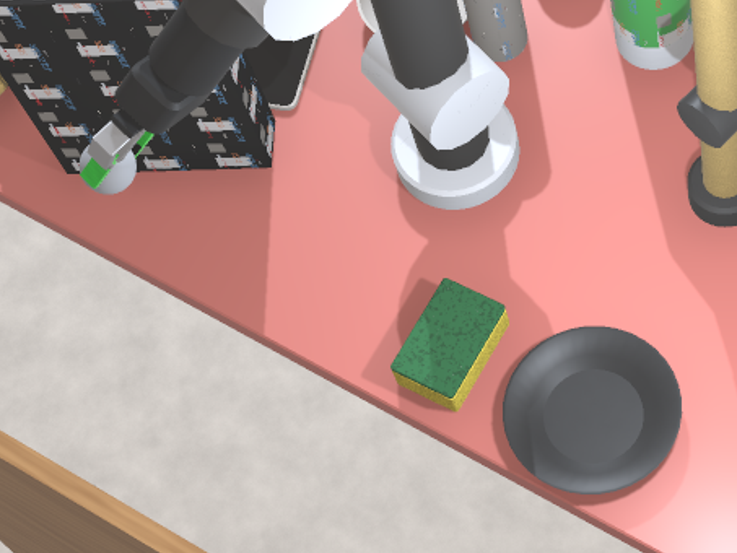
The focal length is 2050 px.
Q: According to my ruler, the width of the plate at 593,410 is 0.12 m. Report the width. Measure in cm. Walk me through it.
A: Actual span ≈ 12.0 cm (from the question)
So the width is 12.0 cm.
